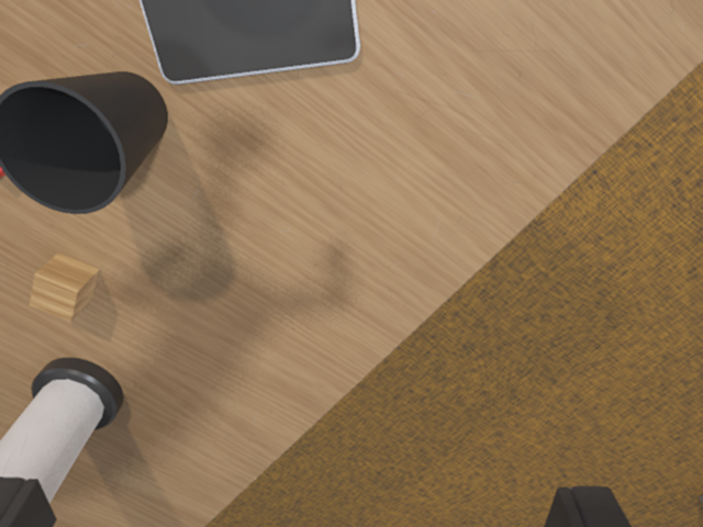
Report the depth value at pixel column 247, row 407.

about 21.8 inches

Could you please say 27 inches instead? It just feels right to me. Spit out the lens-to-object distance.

about 21.8 inches

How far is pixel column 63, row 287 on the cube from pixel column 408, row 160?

about 12.2 inches

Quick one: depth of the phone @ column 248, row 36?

about 14.1 inches

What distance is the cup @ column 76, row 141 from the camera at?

about 14.7 inches

